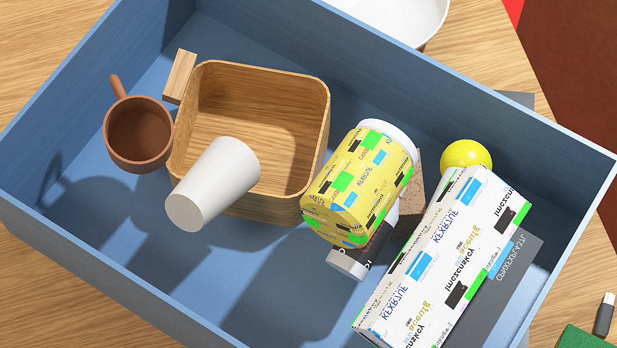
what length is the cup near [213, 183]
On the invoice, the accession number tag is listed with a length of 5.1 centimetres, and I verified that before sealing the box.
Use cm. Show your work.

Distance ≈ 114.4 cm
Endpoints: (173, 223), (249, 147)
Size in pixels = √((249 − 173)² + (223 − 147)²) = 107 px
Focal length ≈ 1030 px
Real size = distance × size in pixels ÷ focal length = 114.4 × 107 ÷ 1030 = 11.9 cm
